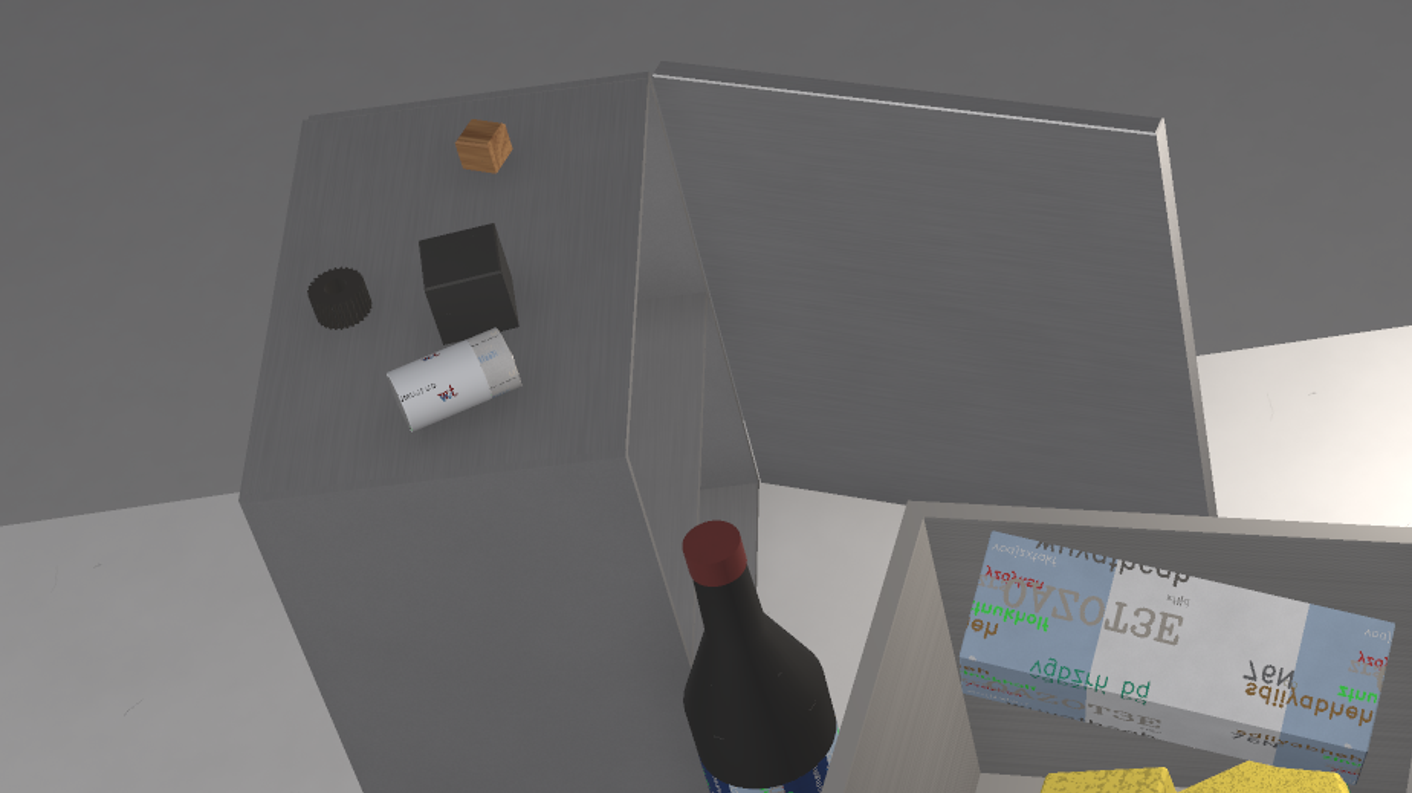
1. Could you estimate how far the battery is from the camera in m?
about 1.76 m
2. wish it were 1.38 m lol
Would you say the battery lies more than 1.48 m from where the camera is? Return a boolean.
true
